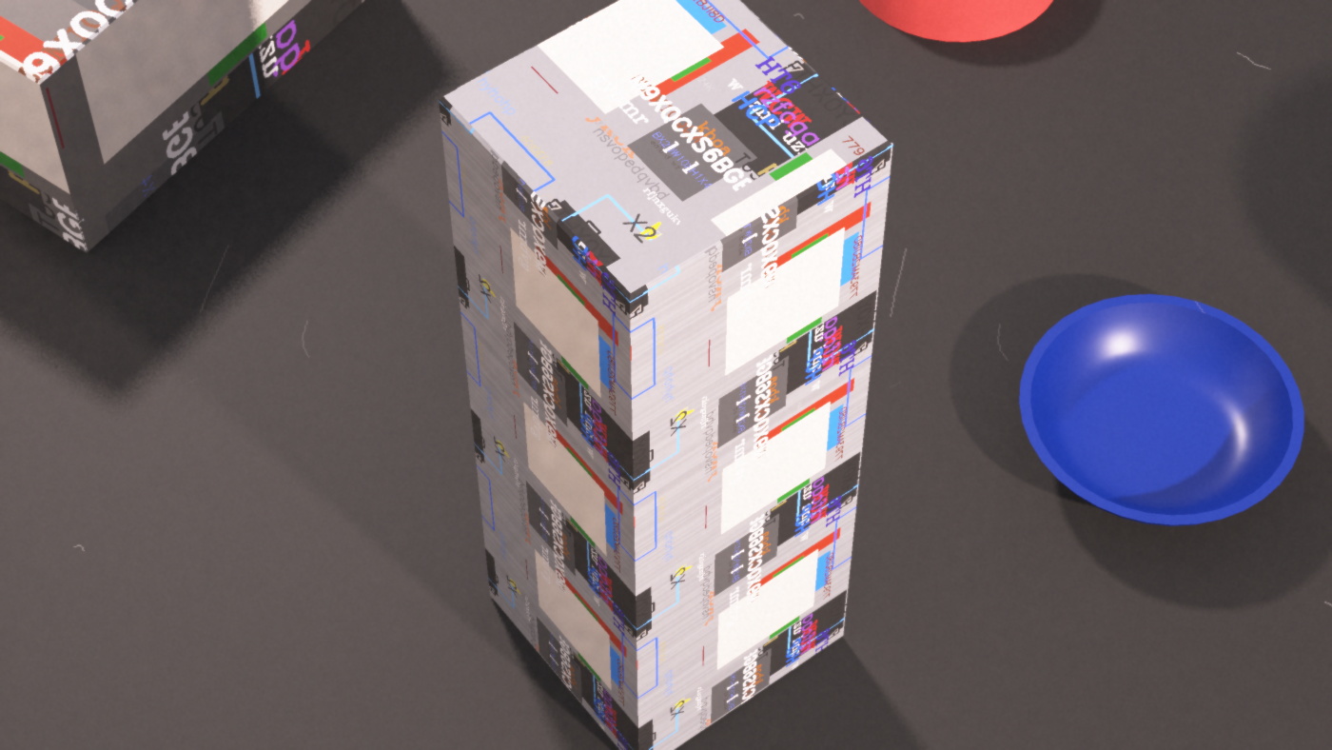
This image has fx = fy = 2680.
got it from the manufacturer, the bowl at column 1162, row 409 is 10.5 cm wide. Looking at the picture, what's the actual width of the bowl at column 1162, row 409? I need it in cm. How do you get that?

Physical size ≈ 10.5 cm (from the question)
Answer: 10.5 cm
